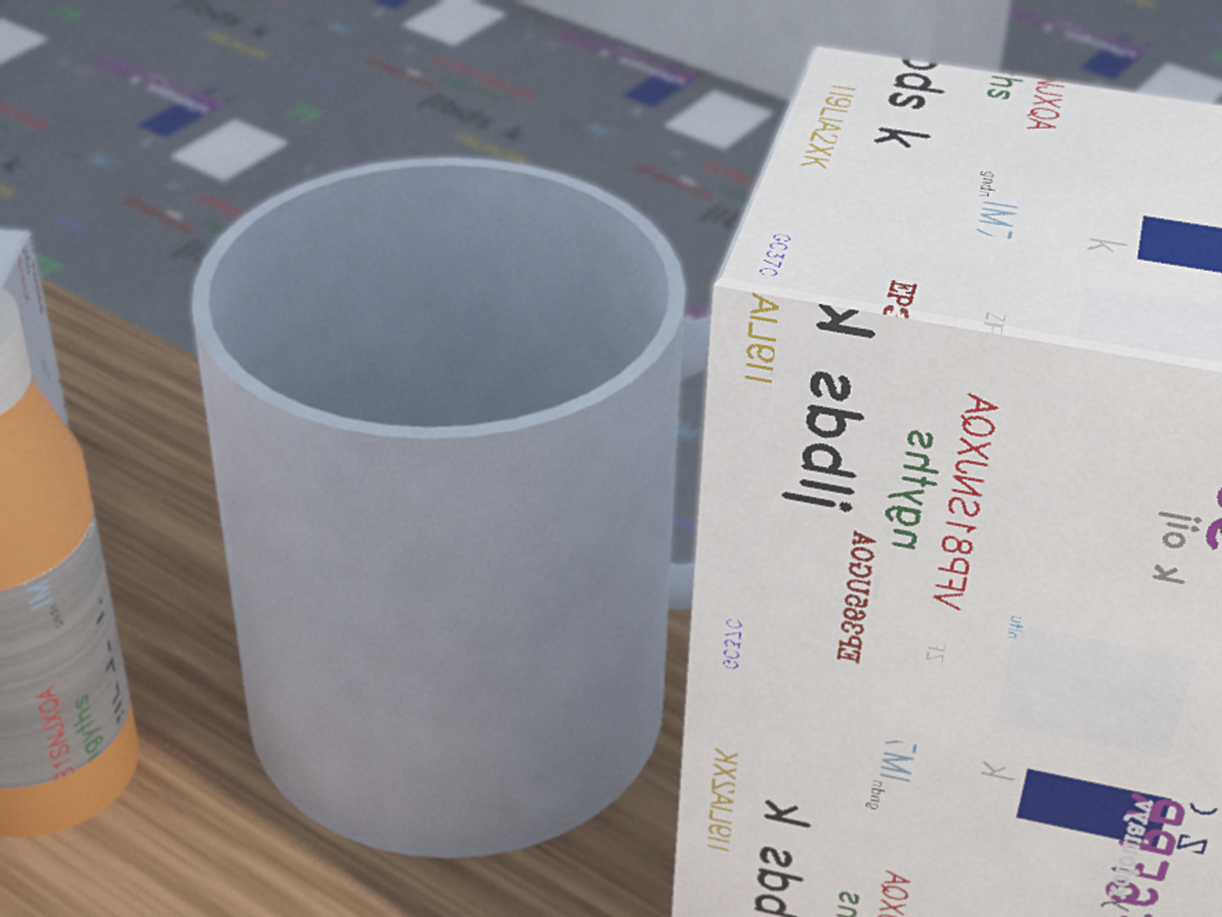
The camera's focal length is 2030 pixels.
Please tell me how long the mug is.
0.14 m
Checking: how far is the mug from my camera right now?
0.358 m
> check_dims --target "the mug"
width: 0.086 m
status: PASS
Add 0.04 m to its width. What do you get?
0.126 m
